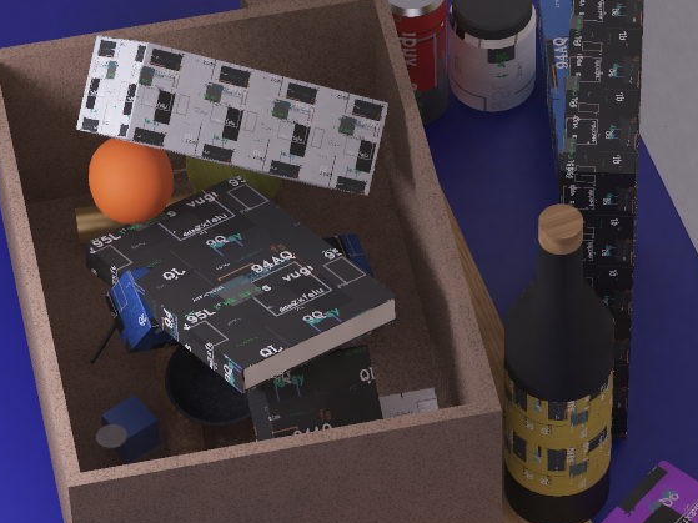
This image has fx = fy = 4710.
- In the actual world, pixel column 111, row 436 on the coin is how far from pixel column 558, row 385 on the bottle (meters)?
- 0.35 metres.
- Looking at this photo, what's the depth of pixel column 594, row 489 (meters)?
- 3.34 metres.
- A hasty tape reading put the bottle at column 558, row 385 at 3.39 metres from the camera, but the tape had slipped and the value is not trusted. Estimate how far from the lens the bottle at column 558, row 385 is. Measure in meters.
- 3.23 metres.
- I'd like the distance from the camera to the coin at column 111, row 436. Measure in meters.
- 3.38 metres.
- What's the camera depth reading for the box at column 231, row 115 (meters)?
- 3.32 metres.
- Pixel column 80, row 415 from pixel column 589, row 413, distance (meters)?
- 0.4 metres.
